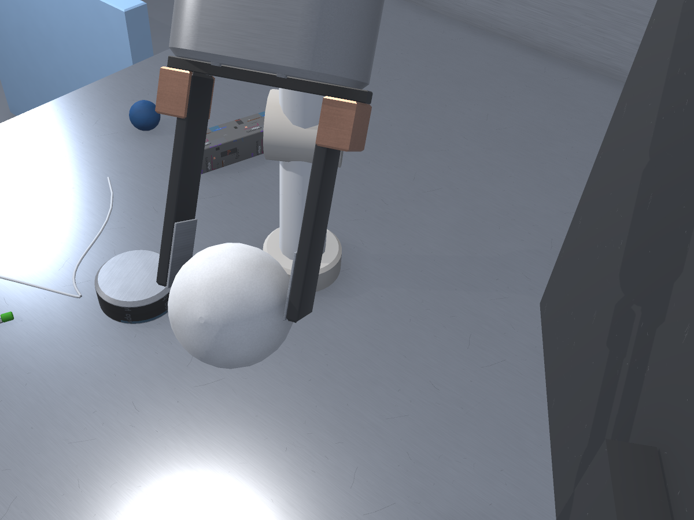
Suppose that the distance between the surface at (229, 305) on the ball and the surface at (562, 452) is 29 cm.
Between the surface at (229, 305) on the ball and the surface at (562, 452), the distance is 29 cm.
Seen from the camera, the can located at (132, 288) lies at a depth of 71.3 cm.
